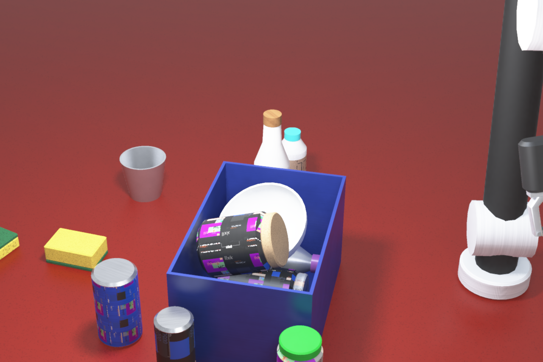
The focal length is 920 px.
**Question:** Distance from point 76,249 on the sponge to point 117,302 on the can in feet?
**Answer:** 0.7

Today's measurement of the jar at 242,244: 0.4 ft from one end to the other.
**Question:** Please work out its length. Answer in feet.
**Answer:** 0.4

